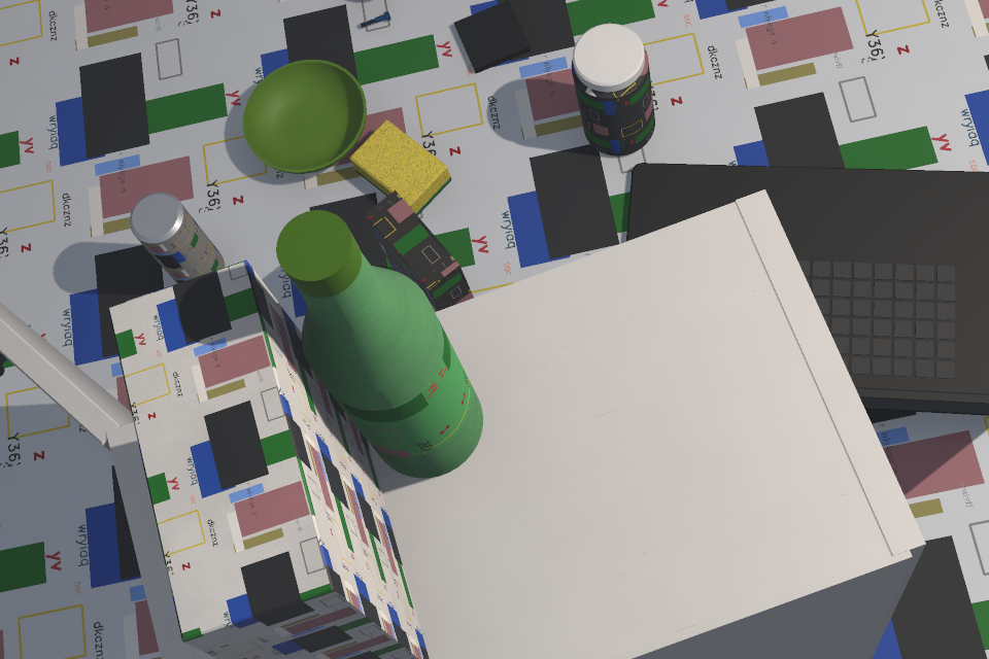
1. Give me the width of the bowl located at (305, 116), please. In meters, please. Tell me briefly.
The bowl located at (305, 116): about 0.13 m.
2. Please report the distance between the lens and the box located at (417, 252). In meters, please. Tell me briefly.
About 1.36 m.
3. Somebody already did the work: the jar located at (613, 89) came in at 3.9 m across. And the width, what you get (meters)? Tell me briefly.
It looks closer to 0.07 m, so I'd double-check that 3.9 m.
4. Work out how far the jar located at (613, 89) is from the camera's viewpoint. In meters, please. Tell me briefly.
About 1.44 m.
